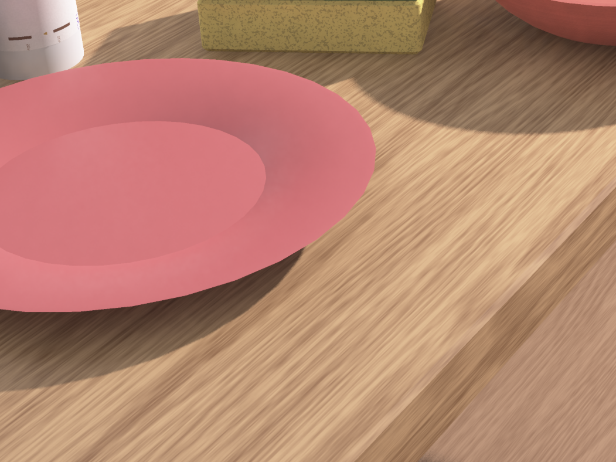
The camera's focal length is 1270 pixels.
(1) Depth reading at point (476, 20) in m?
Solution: 0.634 m.
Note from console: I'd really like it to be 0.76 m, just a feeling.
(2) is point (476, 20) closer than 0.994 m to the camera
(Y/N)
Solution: Y.
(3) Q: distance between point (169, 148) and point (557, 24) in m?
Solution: 0.184 m.
